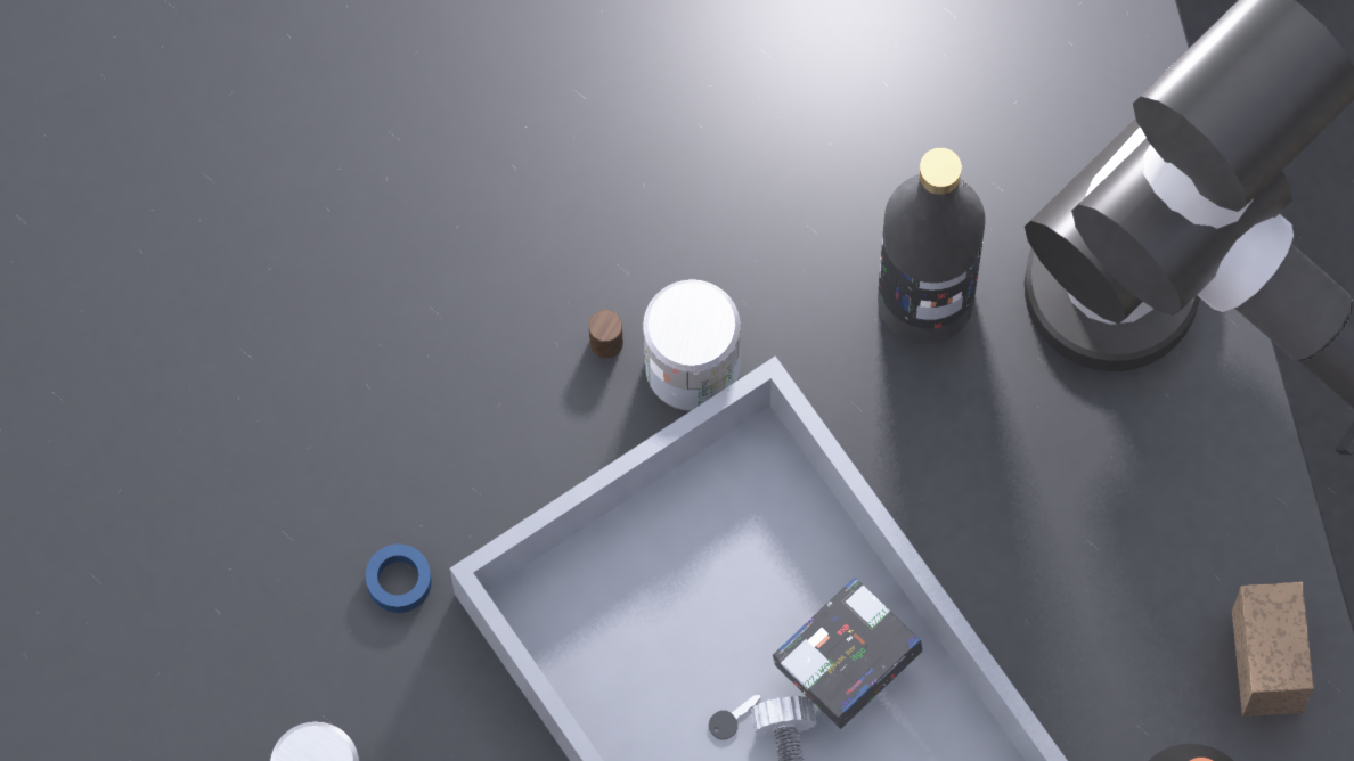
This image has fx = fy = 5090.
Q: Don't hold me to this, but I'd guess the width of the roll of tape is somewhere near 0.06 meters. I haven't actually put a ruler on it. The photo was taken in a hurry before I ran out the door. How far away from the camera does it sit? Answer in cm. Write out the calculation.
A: Actual size: about 5.0 cm
Edges: (366, 578), (431, 578)
Size in pixels = 431 - 366 = 65 px
Distance from the camera = focal length * actual size / size in pixels = 5090 * 5.0 / 65 = 391.5 cm
